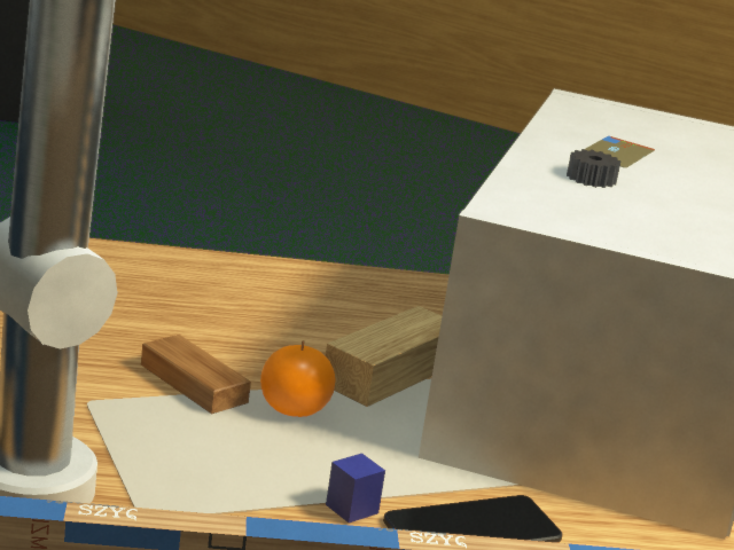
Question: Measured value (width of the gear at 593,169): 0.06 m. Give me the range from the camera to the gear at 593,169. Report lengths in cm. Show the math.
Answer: True span = 6.0 cm (given)
Edges: (569, 163), (618, 173)
Span in the image = √((618 − 569)² + (173 − 163)²) = 50 px
Focal length ≈ 1600 px
Depth = focal length × true span ÷ span in the image = 1600 × 6.0 ÷ 50 = 192.0 cm
